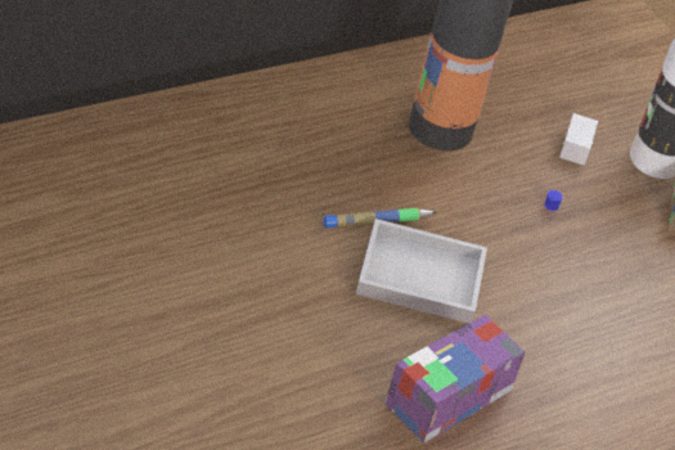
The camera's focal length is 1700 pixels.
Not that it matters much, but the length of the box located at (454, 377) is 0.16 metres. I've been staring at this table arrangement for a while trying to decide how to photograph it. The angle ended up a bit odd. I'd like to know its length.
0.16 metres
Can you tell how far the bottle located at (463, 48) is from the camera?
2.17 metres
